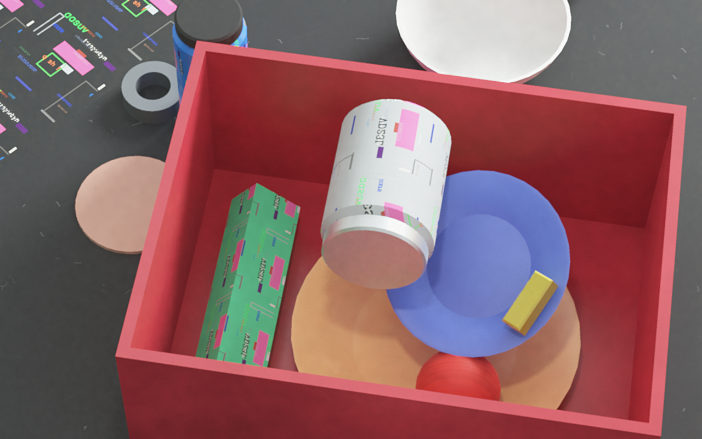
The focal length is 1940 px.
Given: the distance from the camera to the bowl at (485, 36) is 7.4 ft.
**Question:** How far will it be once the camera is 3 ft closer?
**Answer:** 4.4 ft

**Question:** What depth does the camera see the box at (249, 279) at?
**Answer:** 6.5 ft

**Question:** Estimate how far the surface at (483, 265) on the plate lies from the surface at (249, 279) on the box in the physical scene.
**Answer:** 0.8 ft

